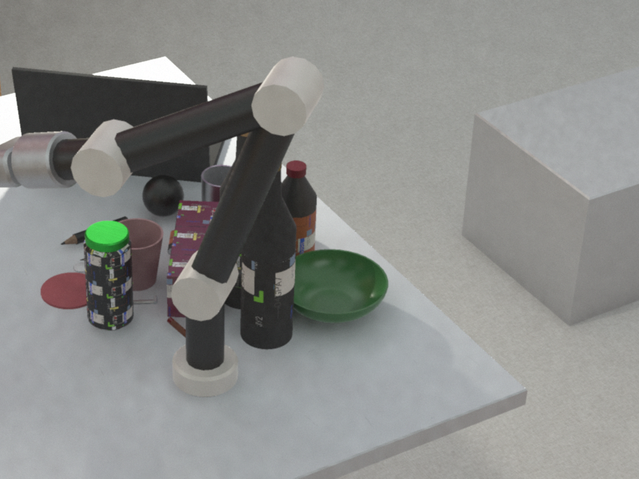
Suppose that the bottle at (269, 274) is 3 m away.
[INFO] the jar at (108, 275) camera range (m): 3.05
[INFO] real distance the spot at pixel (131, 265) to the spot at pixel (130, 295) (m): 0.06
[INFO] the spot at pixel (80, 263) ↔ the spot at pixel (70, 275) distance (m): 0.05
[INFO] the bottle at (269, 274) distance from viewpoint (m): 3
